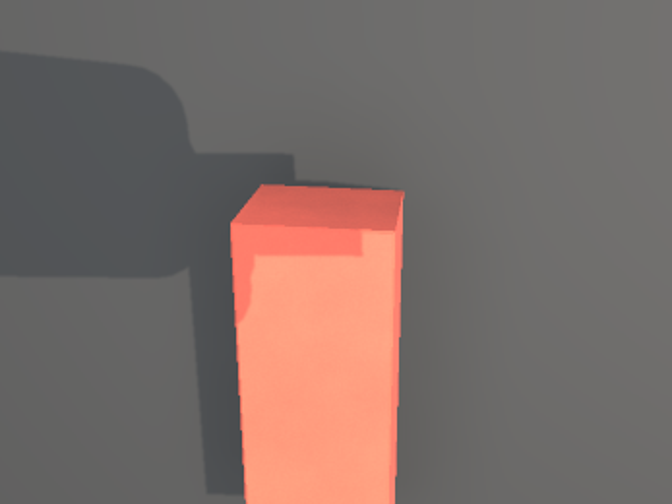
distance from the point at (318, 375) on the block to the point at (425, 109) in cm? 8.2 centimeters
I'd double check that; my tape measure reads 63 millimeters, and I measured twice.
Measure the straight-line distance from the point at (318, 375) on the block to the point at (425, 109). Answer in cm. 6.3 centimeters
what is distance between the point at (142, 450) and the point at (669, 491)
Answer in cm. 14.1 centimeters
